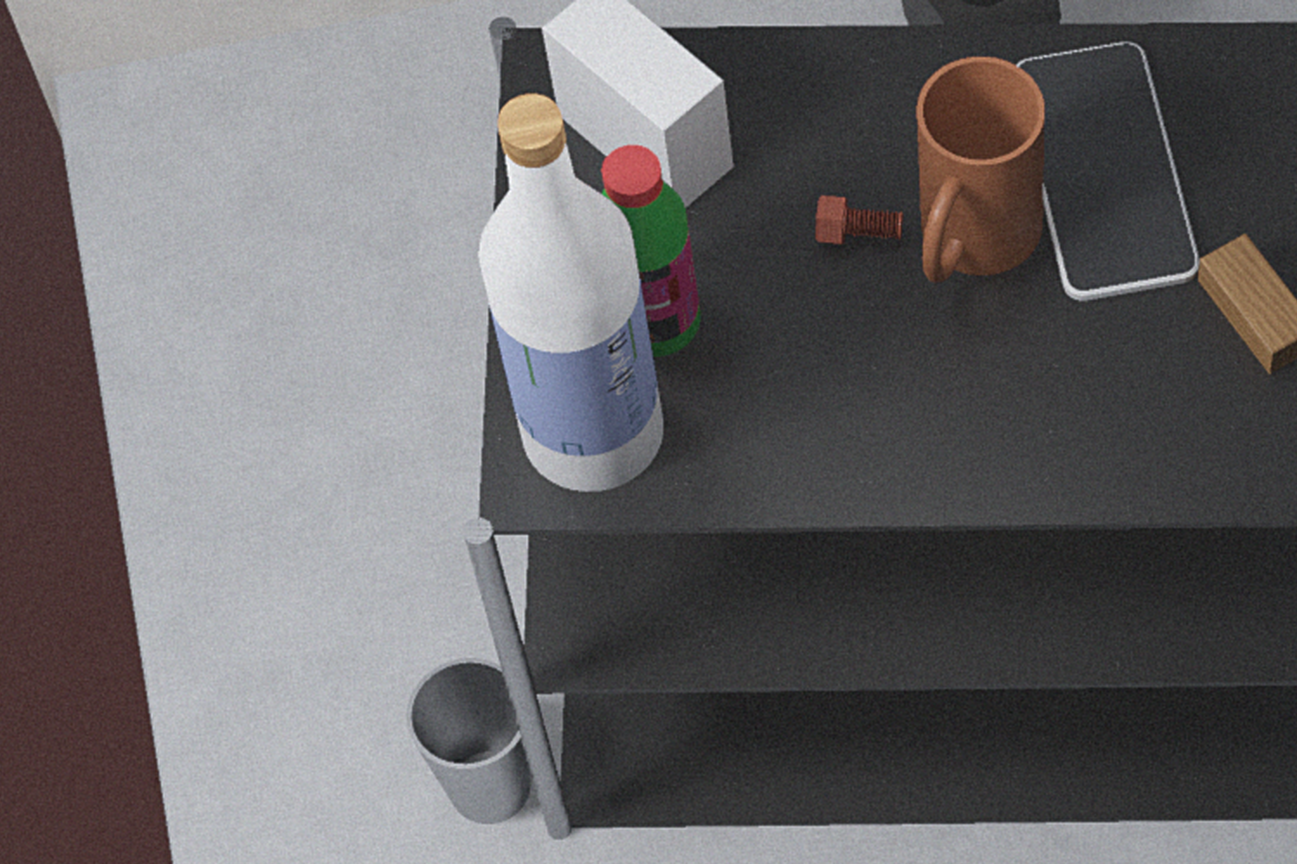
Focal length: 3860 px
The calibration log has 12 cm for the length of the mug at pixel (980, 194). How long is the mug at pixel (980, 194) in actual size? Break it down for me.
Physical size = 12.0 cm (given)
No estimate is needed, so the answer is 12.0 cm.
